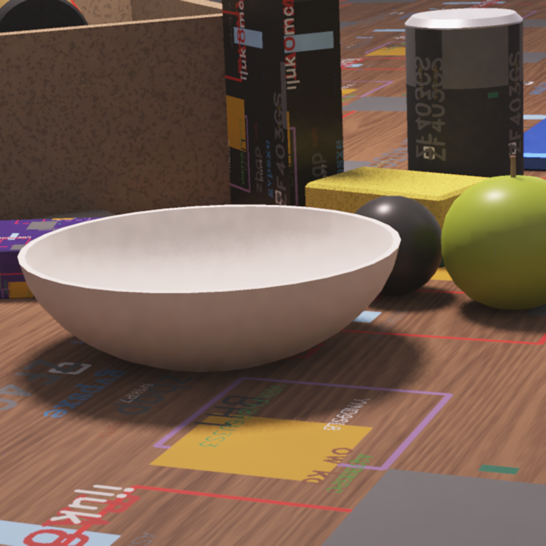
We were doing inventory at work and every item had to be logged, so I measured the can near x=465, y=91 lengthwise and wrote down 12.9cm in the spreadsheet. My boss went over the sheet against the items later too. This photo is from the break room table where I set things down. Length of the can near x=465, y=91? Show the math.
Actual size = 12.9 cm (from the question)
No estimate is needed, so the answer is 12.9 cm.
